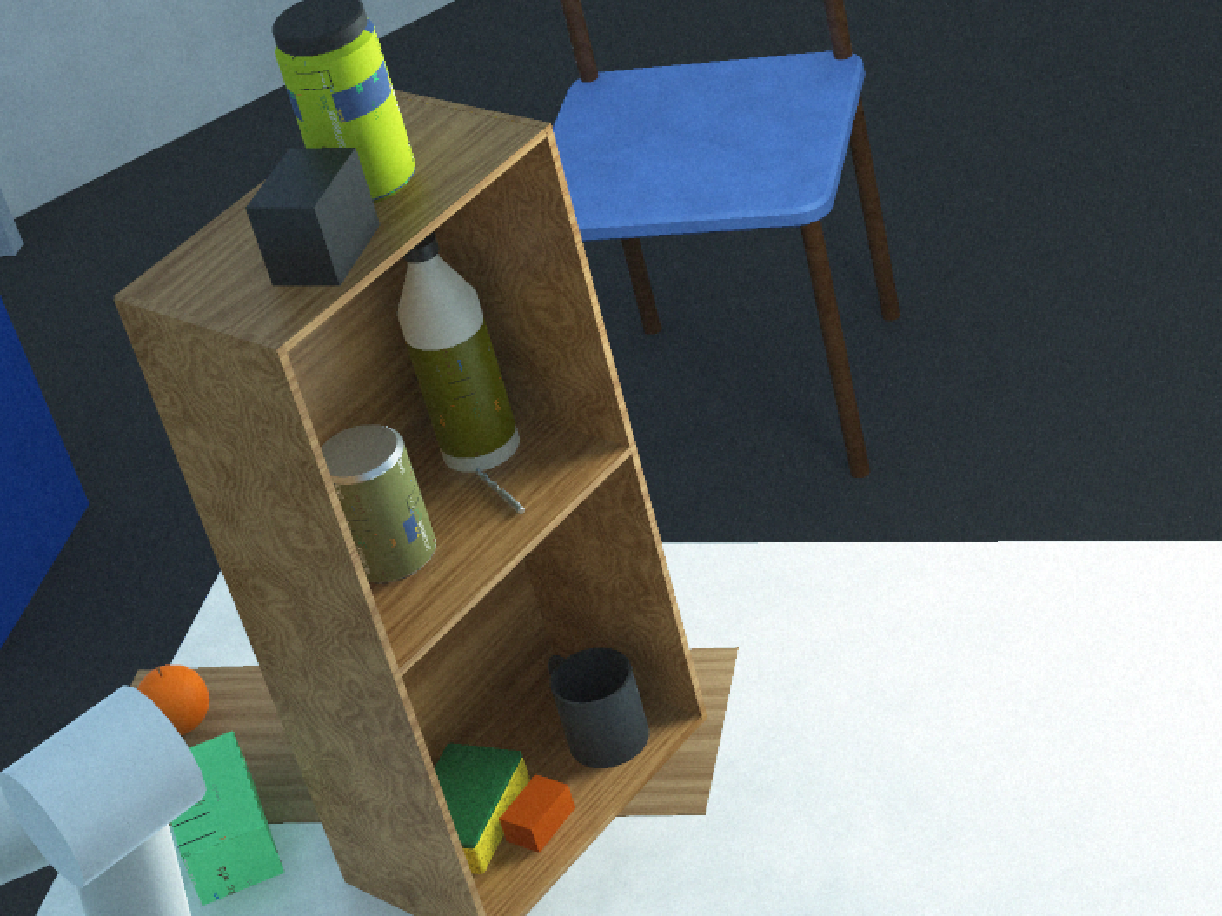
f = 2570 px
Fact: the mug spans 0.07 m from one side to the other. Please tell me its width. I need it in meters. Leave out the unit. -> 0.07
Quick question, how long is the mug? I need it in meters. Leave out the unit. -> 0.1
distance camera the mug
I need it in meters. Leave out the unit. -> 2.18
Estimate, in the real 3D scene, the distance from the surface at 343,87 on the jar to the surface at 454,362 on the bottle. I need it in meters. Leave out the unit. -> 0.3
